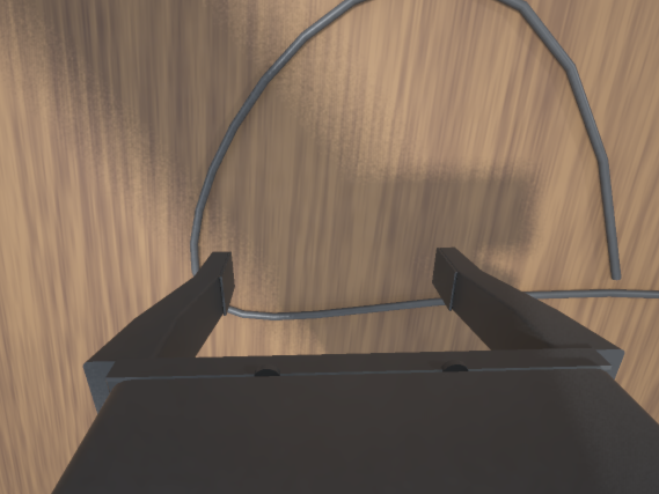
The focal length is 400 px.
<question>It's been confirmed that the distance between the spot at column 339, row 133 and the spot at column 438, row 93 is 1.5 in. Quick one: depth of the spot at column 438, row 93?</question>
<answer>roughly 5.7 in</answer>
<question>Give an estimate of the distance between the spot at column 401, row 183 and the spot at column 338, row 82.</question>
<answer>roughly 1.7 in</answer>
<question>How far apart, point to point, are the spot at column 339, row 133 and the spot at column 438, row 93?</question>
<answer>1.5 in</answer>
